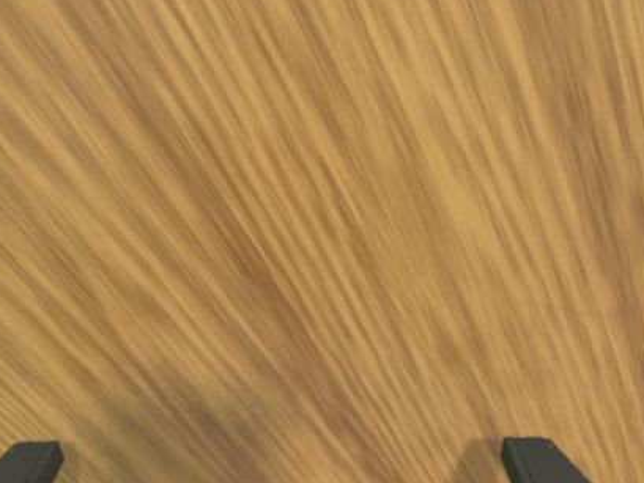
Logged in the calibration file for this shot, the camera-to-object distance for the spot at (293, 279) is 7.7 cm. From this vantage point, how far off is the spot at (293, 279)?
That's 7.7 cm.
